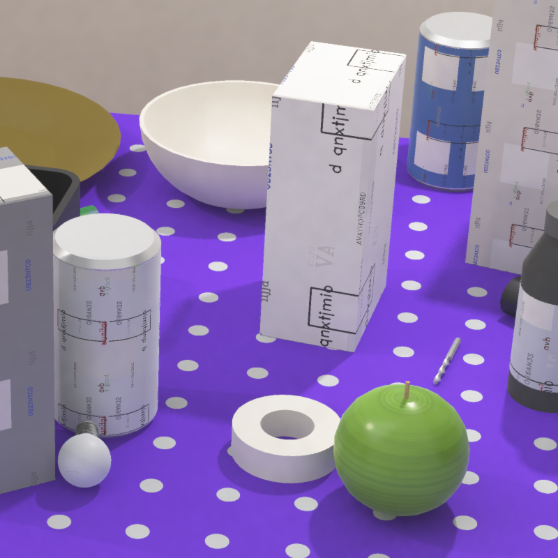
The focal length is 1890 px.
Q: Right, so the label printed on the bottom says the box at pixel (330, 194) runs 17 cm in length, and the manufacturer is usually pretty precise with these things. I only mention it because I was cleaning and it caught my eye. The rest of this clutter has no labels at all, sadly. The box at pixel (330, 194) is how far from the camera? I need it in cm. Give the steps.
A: Physical size = 17.0 cm (as stated)
Edges: (315, 344), (341, 46)
Size in pixels = sqrt((341 - 315)^2 + (344 - 46)^2) = 299 px
Depth = focal length * physical size / size in pixels = 1890 * 17.0 / 299 = 107.5 cm
